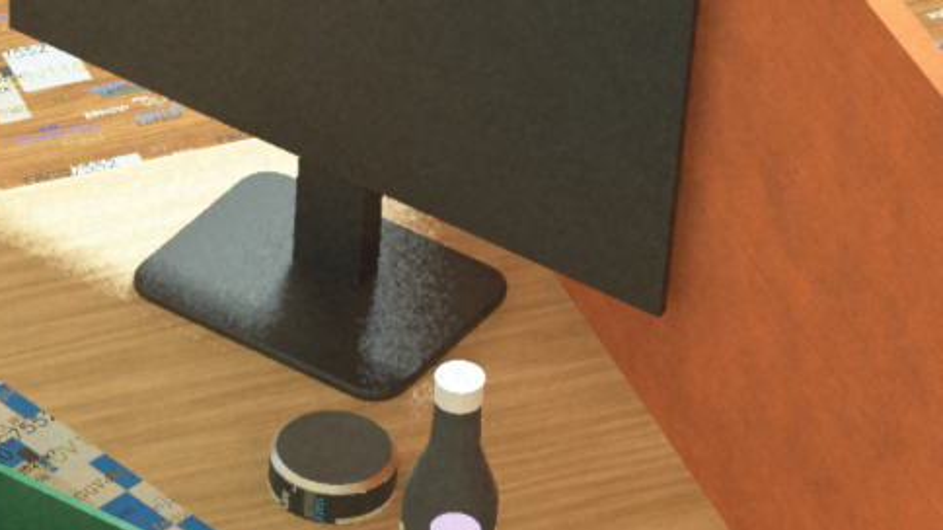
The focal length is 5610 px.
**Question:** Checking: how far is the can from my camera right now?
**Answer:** 3.67 m, roughly.

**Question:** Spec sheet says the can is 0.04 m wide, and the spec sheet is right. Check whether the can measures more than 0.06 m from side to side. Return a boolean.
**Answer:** False

